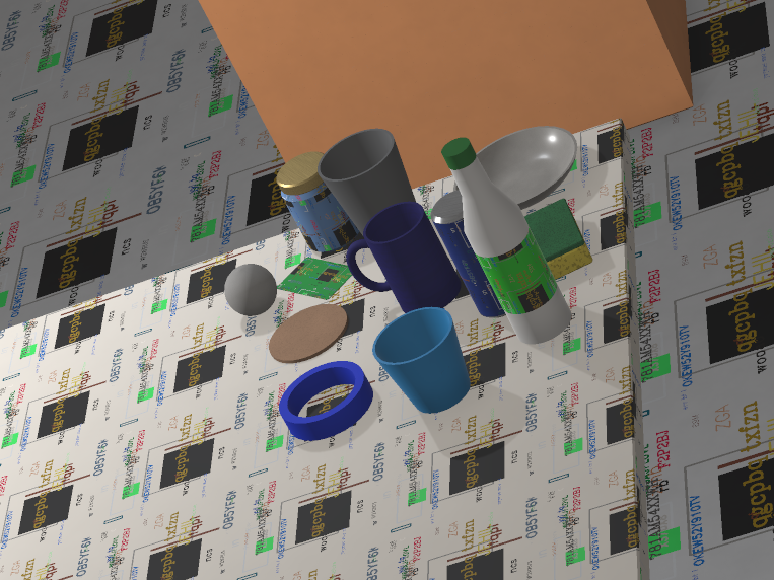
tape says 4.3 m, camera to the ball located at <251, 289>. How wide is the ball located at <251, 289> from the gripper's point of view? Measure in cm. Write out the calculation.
Depth = 430.0 cm (from the question)
Opposite edges: (232, 271), (268, 307)
Size in the image = √((268 − 232)² + (307 − 271)²) = 51 px
Focal length ≈ 3340 px
True size = depth × size in the image / focal length = 430.0 × 51 / 3340 = 6.6 cm
